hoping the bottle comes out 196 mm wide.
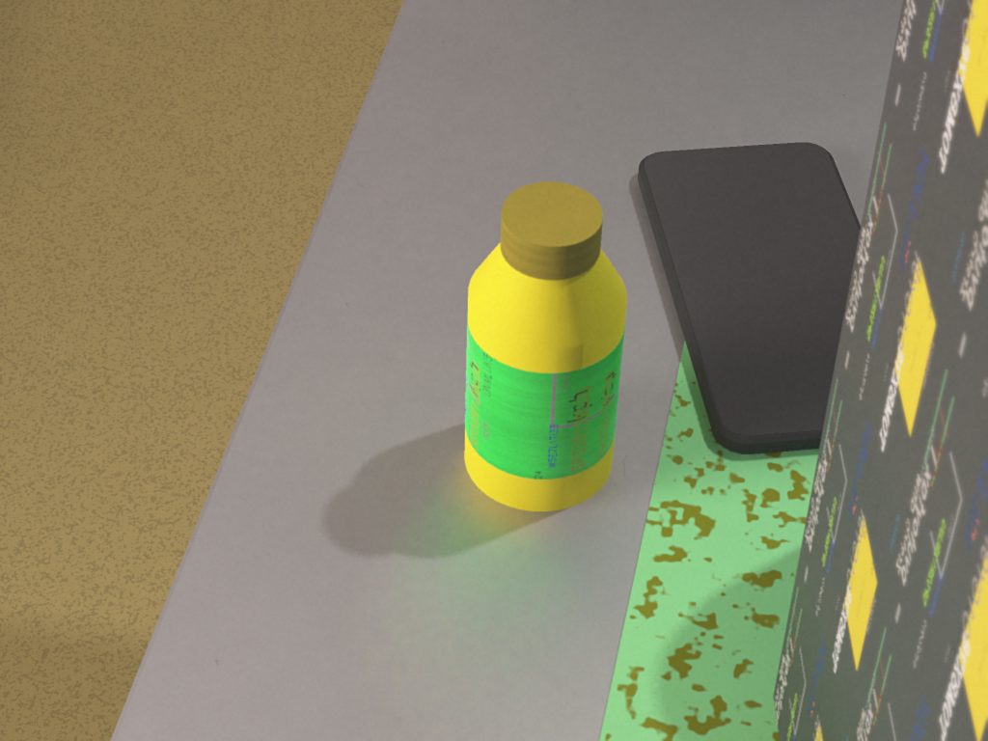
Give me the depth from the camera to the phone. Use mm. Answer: 754
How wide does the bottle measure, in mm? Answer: 47
